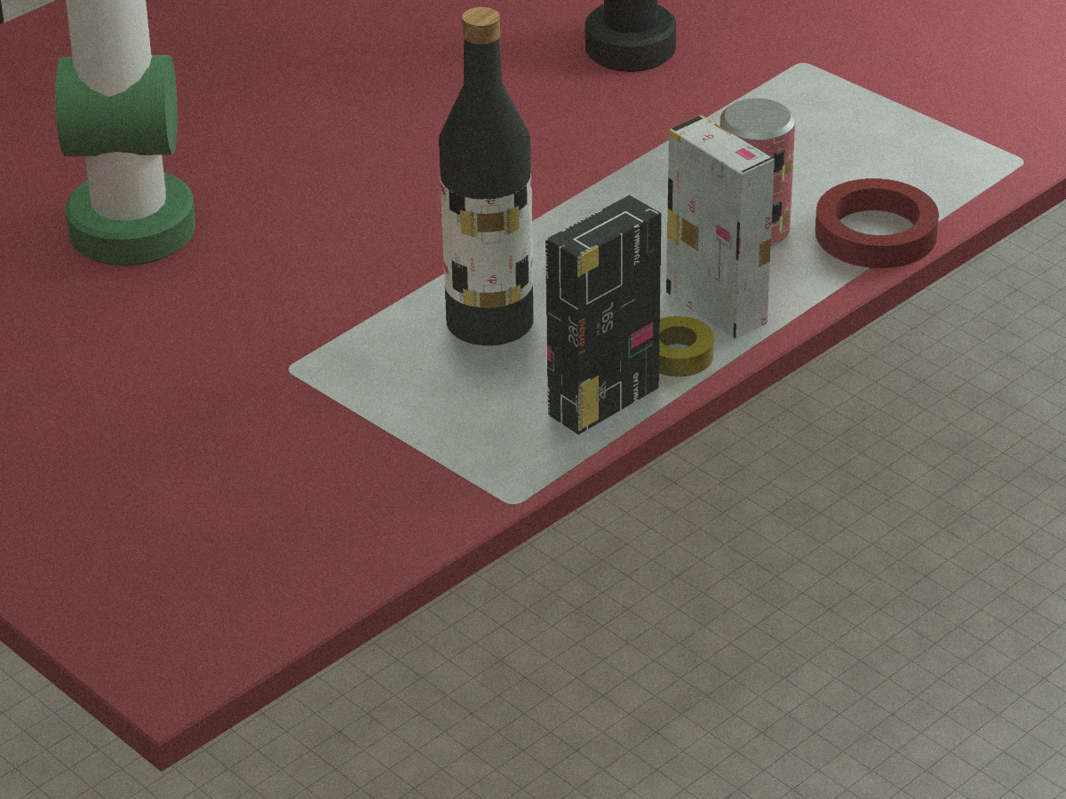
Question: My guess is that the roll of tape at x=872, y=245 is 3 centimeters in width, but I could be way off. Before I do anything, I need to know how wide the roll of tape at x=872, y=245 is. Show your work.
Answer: Depth: about 253.3 cm
Endpoints: (815, 223), (937, 223)
Size in the image = 937 - 815 = 122 px
Focal length: about 2840 px
Actual size = depth * size in the image / focal length = 253.3 * 122 / 2840 = 10.9 cm
